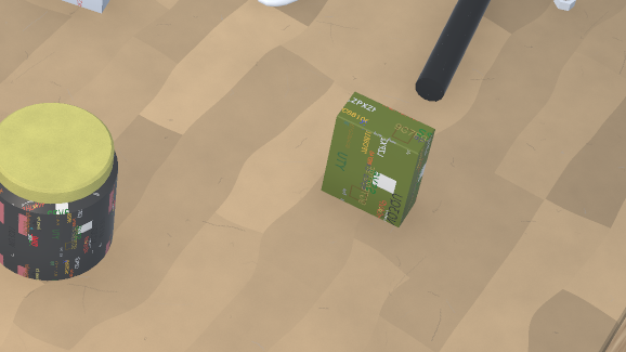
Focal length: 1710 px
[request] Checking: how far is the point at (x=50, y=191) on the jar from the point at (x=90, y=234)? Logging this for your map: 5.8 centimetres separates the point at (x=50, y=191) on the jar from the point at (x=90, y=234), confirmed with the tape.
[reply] 5.8 centimetres.
